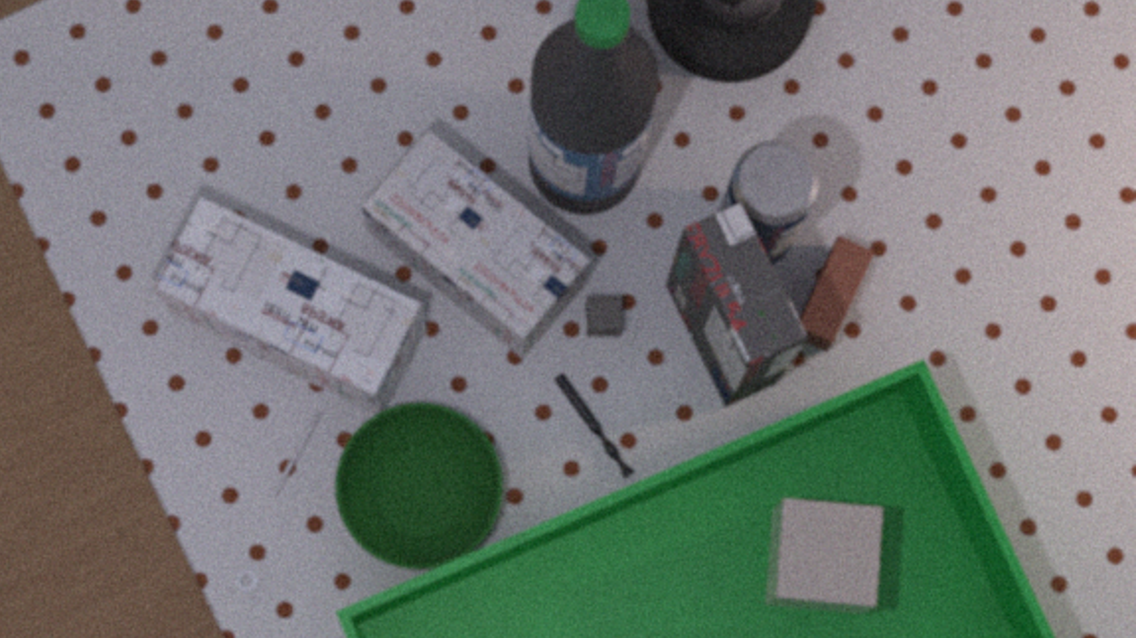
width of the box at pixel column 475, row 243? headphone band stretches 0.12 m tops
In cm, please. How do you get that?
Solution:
Distance from the camera ≈ 148.7 cm
Endpoints: (437, 289), (512, 198)
Size in the image = sqrt((512 - 437)^2 + (289 - 198)^2) = 118 px
Focal length ≈ 2320 px
Physical size = distance from the camera * size in the image / focal length = 148.7 * 118 / 2320 = 7.6 cm
